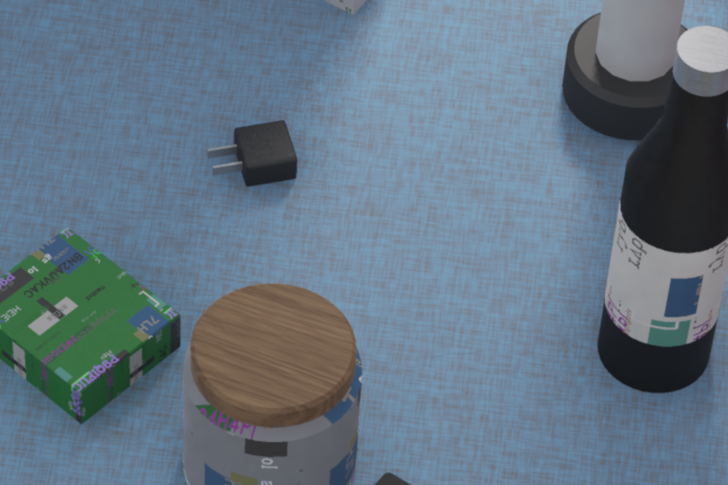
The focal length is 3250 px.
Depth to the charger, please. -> ~5.8 ft
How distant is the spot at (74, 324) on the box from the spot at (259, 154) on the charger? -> ~0.5 ft
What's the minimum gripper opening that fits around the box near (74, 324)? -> ~0.3 ft
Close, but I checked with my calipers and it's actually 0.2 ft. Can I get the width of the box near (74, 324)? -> 0.2 ft
